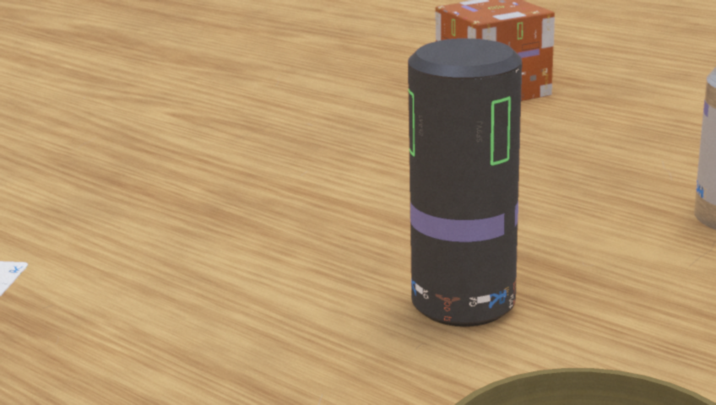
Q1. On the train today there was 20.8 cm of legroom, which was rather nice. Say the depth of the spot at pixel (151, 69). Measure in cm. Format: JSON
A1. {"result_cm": 98.3}

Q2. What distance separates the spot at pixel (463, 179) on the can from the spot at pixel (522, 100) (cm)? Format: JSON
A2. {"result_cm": 35.9}

